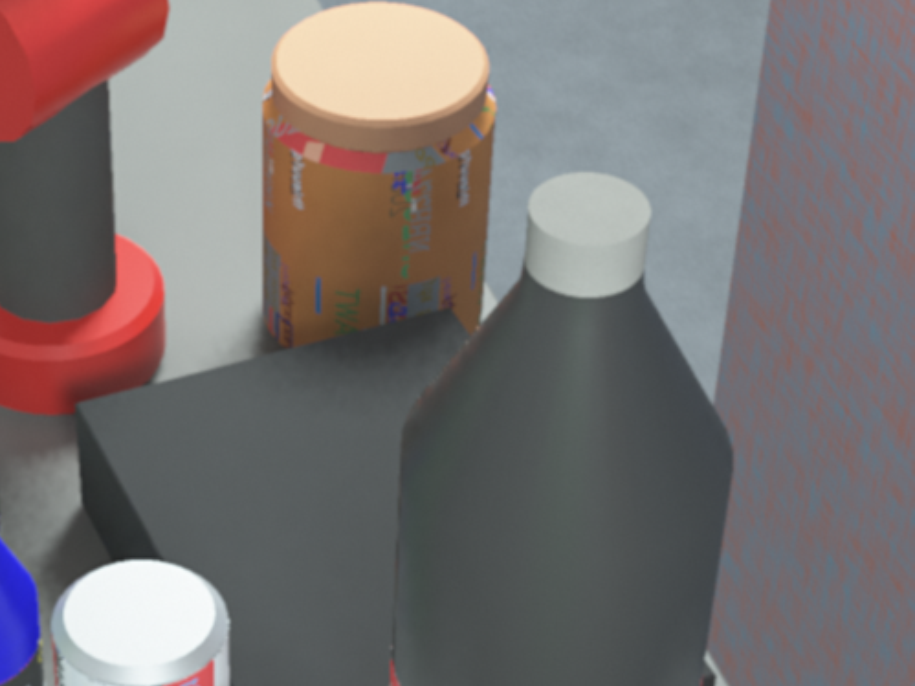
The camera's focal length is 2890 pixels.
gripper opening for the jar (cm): 8.7
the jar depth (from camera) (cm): 107.6
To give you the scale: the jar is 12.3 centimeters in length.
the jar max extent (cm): 12.3
